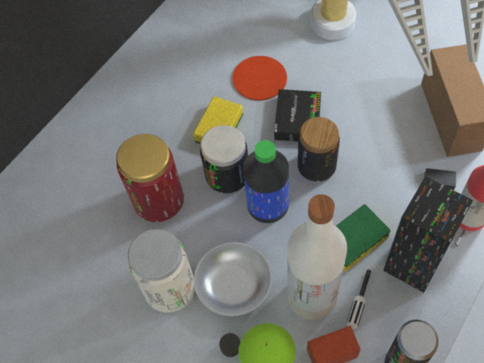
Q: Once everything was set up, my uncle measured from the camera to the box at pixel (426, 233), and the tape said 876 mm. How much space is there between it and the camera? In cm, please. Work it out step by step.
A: Depth ≈ 87.6 cm (given)
No estimate is needed, so the answer is 87.6 cm.
